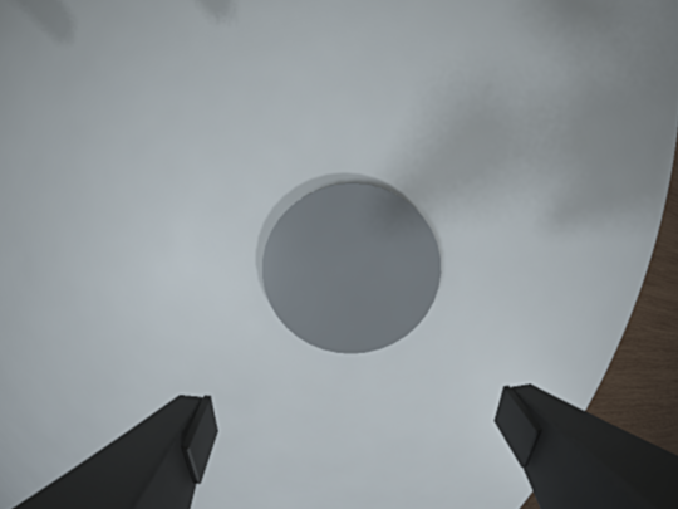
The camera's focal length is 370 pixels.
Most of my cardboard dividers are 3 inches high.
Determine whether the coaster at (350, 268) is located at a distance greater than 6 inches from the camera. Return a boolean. true
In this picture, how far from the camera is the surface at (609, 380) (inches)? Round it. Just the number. 48
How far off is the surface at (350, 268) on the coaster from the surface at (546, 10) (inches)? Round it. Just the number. 7
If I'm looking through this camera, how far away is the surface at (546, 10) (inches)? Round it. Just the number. 6
